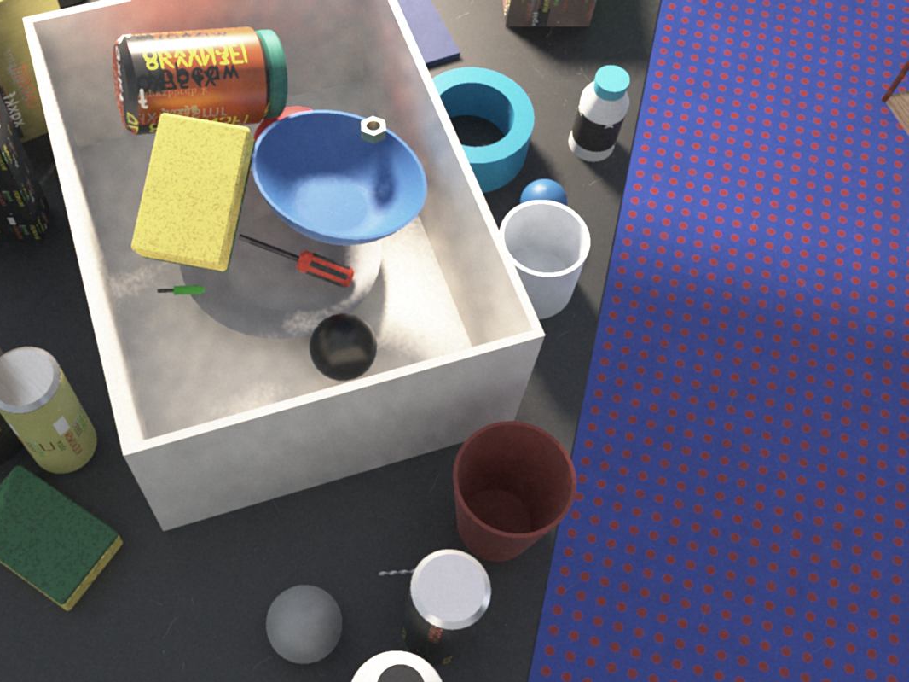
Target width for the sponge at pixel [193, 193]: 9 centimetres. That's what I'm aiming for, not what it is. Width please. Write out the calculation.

Distance from the camera: about 81.7 cm
Endpoints: (145, 182), (242, 202)
Size in pixels = sqrt((242 - 145)^2 + (202 - 182)^2) = 99 px
Focal length: about 1060 px
True size = distance from the camera * size in pixels / focal length = 81.7 * 99 / 1060 = 7.6 cm
